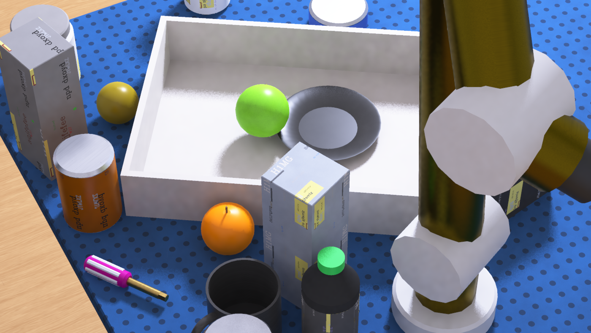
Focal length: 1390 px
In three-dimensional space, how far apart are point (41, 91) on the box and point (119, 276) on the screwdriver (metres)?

0.25 meters

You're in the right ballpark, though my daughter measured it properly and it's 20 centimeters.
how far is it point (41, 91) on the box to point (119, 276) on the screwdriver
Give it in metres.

0.2 meters

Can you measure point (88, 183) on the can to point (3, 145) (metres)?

1.21 meters

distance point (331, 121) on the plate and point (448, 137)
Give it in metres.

0.54 meters

